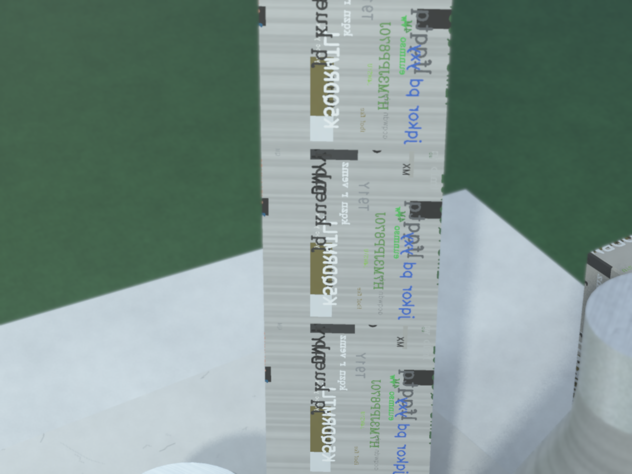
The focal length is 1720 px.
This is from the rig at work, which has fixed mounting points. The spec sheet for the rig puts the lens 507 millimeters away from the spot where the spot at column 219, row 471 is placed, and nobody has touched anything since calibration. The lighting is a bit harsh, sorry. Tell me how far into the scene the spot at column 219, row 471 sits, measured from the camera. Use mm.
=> 507 millimeters
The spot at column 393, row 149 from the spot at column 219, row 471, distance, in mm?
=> 124 millimeters
